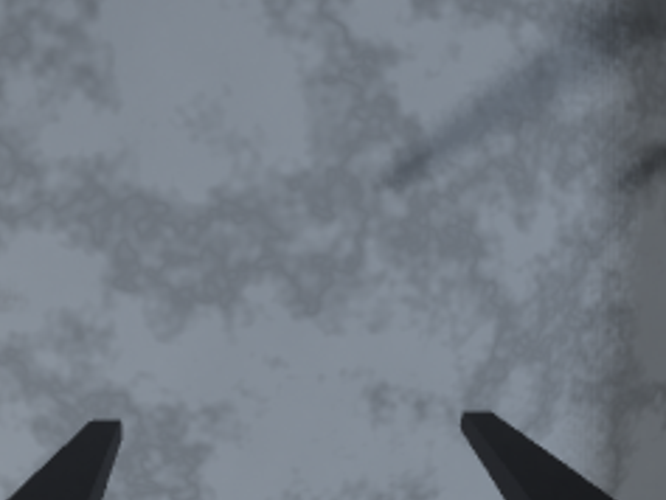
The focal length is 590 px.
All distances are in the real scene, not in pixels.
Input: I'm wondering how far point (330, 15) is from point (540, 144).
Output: 2.8 in.
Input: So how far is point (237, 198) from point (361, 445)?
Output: 3.3 in.
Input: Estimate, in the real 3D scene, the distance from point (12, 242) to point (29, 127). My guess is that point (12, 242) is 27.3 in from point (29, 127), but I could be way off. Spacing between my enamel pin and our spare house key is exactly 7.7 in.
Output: 1.2 in.
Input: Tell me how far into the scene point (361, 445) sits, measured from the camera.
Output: 6.9 in.
